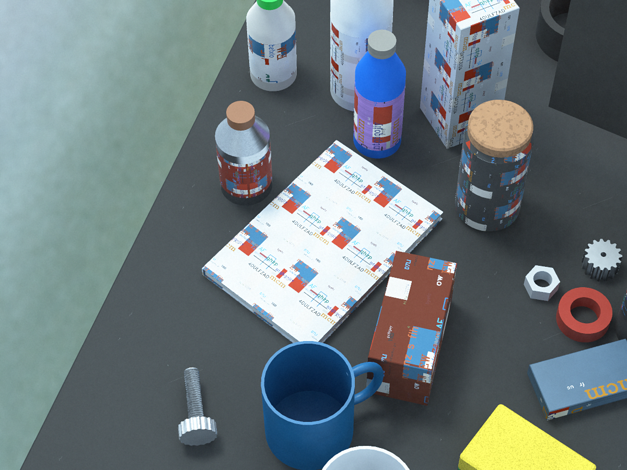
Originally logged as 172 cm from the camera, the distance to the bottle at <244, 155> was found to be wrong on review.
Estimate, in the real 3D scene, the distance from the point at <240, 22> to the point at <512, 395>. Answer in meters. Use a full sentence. The vector from the point at <240, 22> to the point at <512, 395> has a length of 1.08 m.
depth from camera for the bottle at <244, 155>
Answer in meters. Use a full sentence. Measured from the camera, the bottle at <244, 155> is 1.52 m away.
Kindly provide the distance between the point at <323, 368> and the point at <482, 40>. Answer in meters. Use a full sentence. In the real scene, the point at <323, 368> and the point at <482, 40> are separated by 0.39 m, point to point.
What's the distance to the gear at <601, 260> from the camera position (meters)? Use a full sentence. Seen from the camera, the gear at <601, 260> lies at a depth of 1.52 m.
